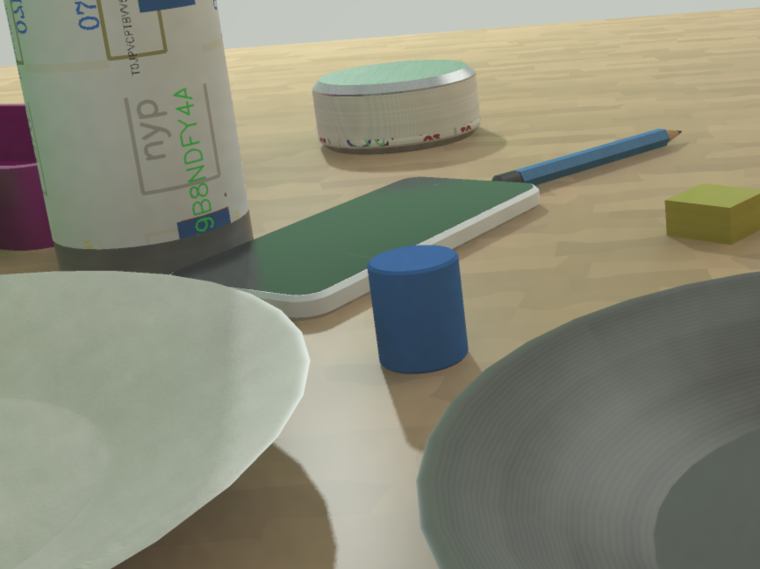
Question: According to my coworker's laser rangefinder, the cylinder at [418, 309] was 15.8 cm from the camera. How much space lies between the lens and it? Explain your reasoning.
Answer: Depth ≈ 15.8 cm (from the question)
No estimate is needed, so the answer is 15.8 cm.
